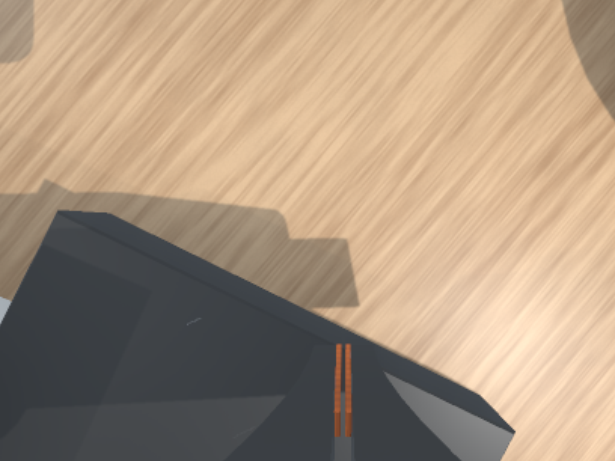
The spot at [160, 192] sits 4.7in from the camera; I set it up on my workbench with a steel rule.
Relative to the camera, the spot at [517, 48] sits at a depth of 4.5in.
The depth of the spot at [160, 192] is 4.7in.
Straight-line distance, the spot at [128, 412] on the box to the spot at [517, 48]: 5.8in.
